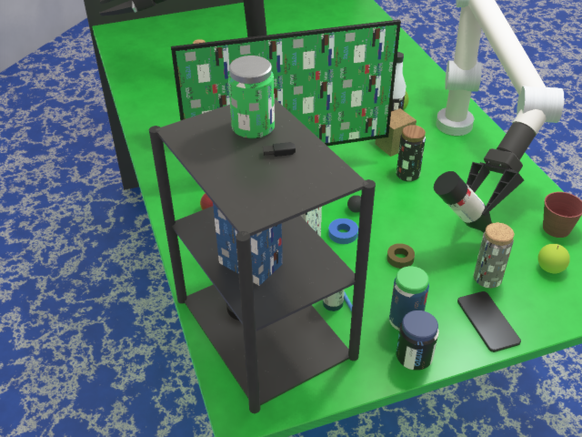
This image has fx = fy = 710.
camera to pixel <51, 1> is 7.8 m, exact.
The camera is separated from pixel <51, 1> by 7.8 m.
